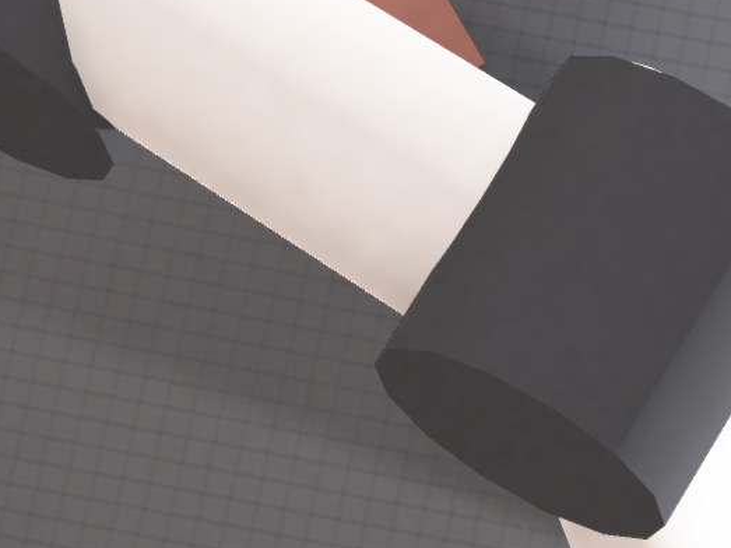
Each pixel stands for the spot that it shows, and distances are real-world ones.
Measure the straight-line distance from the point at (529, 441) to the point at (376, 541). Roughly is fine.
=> It comes to 0.6 m.
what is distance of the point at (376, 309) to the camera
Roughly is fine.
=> That's 2.6 m.
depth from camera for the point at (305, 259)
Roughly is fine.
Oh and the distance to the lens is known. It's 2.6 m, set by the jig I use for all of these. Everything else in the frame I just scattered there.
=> It's 2.6 m away.
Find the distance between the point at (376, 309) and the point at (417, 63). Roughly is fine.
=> I get 0.6 m.
